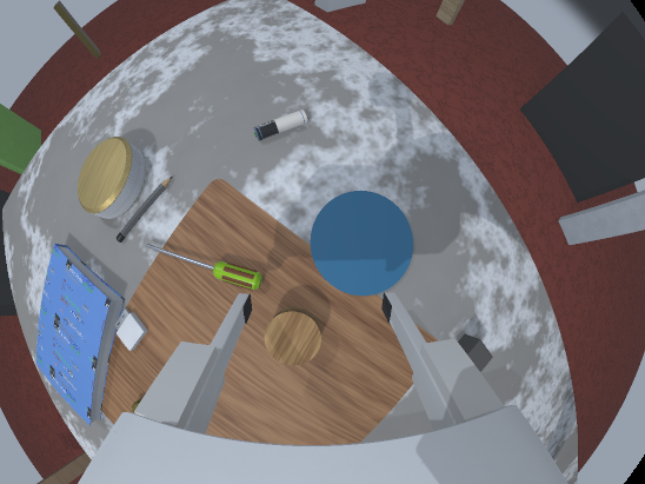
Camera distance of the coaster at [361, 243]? Maybe 20.6cm.
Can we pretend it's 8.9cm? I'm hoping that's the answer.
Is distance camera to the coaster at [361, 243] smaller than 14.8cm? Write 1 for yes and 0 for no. 0
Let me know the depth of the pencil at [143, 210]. The camera is 19.6cm from the pencil at [143, 210].
